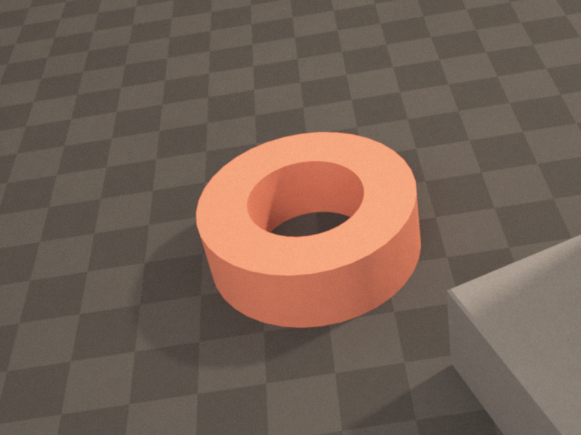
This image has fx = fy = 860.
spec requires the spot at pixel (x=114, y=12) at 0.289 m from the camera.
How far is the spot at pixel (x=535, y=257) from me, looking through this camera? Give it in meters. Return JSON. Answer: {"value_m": 0.193}
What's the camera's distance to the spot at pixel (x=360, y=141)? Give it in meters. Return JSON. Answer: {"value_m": 0.248}
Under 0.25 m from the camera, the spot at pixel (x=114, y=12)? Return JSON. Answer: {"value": false}
